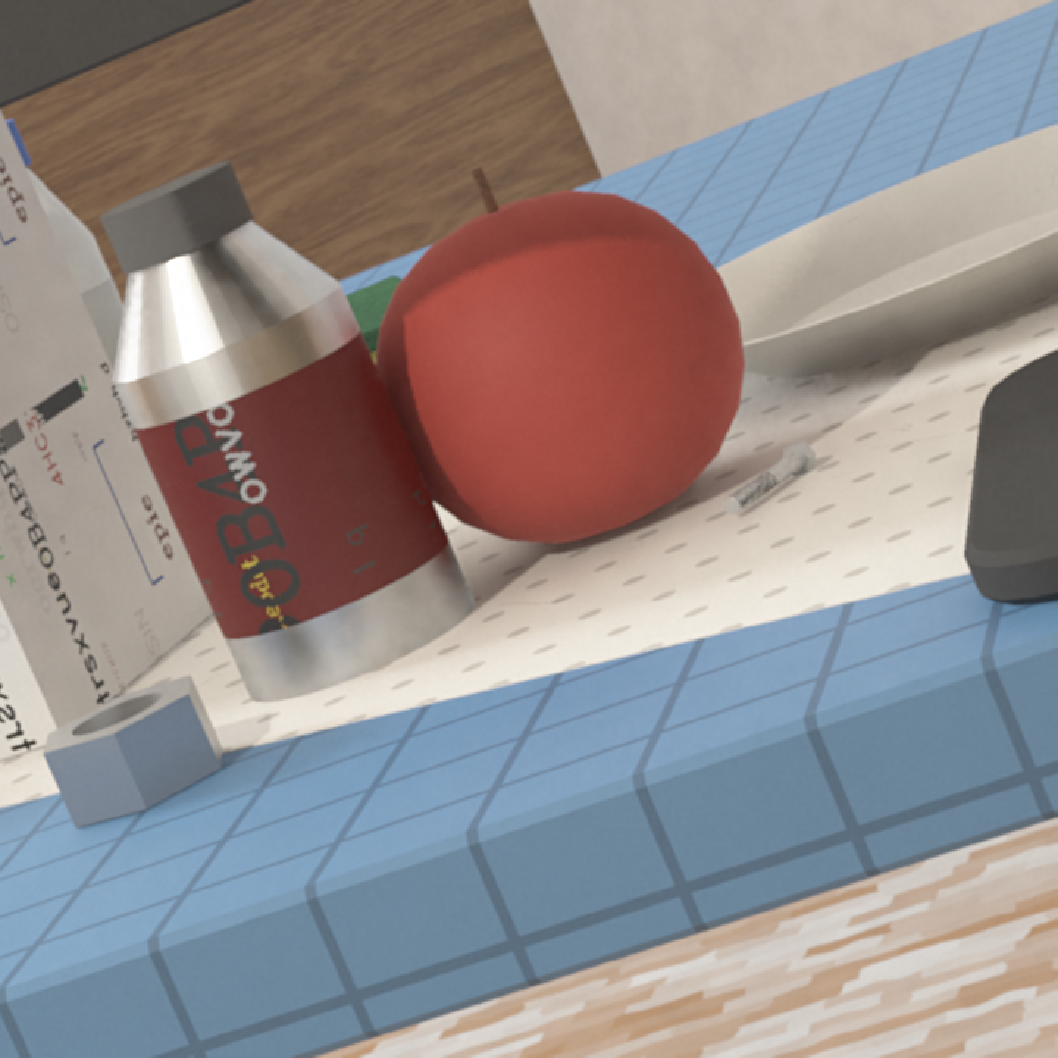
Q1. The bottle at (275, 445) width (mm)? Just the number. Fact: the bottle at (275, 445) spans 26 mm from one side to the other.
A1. 26

